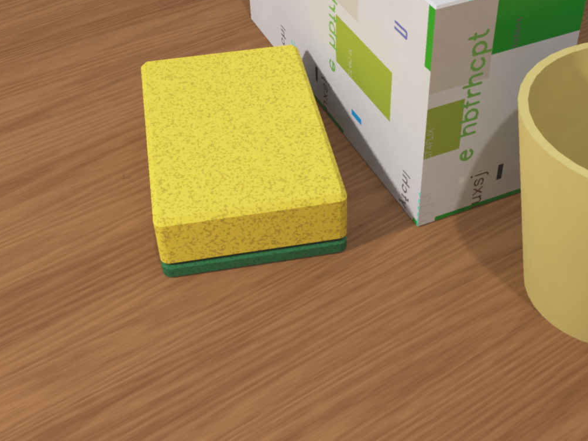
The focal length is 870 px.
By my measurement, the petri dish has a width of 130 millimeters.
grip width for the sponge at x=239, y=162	68 millimeters
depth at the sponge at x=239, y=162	323 millimeters
